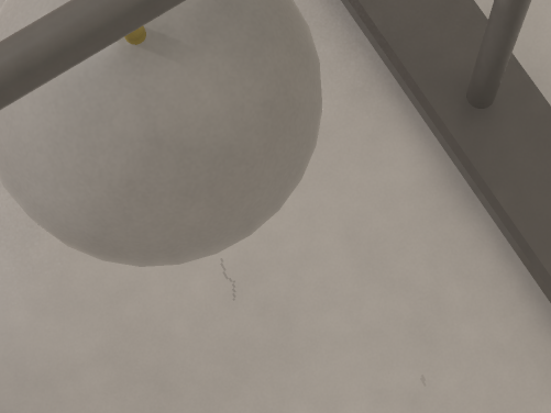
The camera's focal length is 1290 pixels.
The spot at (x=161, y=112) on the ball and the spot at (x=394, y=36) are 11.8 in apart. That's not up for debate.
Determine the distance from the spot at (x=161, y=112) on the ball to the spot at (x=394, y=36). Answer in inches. 11.8 in
